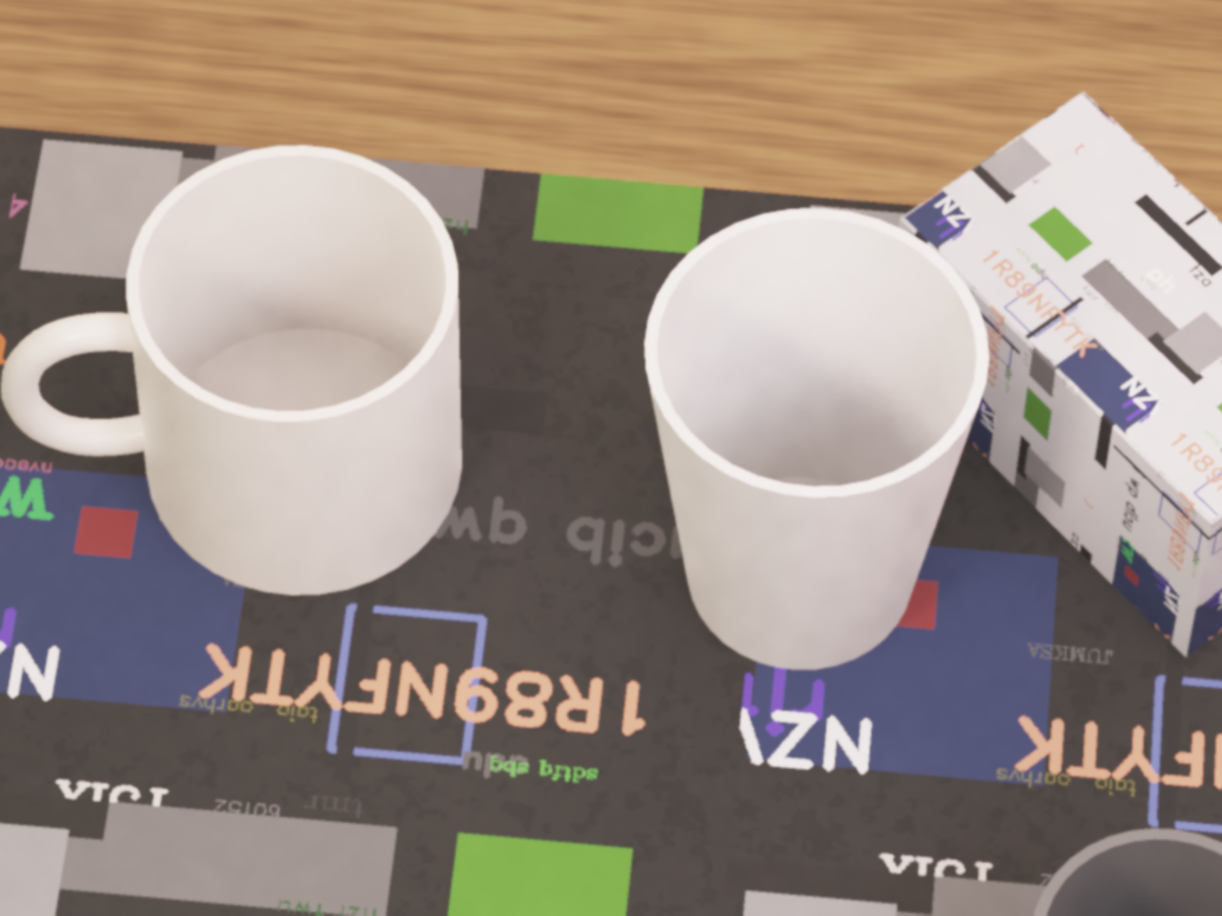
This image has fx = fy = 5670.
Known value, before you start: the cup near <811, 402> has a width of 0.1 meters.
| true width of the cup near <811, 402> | 0.1 meters |
